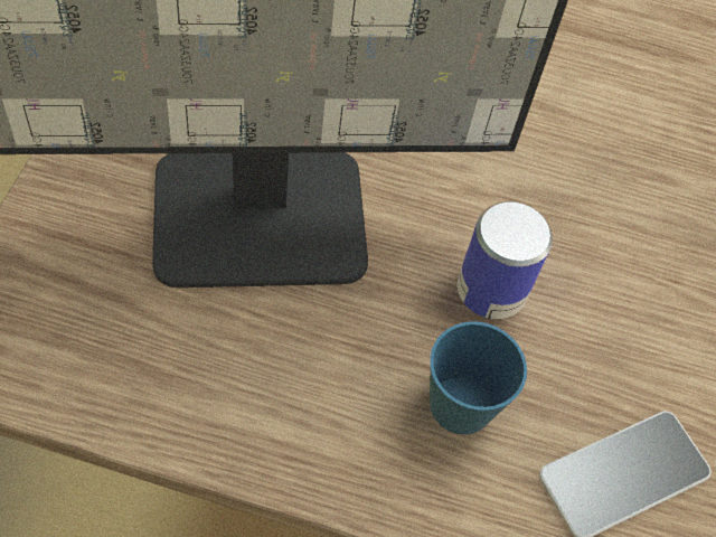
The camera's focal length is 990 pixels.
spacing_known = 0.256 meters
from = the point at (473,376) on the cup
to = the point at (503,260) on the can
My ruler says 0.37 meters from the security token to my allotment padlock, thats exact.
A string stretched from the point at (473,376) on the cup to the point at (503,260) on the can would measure 0.256 meters.
